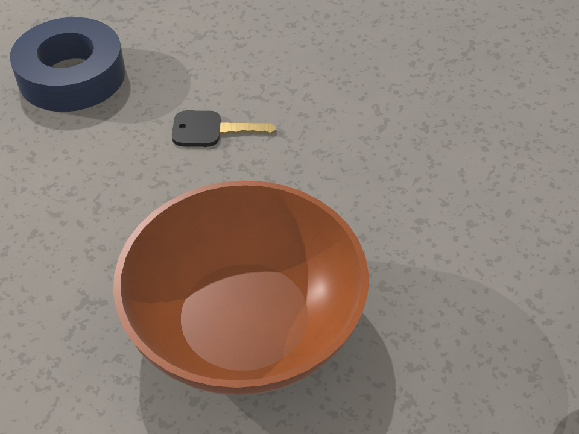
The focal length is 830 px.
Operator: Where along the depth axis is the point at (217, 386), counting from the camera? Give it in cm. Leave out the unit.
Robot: 31.3
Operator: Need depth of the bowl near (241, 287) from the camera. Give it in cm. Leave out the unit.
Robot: 38
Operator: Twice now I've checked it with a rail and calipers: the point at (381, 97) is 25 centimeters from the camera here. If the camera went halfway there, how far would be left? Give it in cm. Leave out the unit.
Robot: 12.5
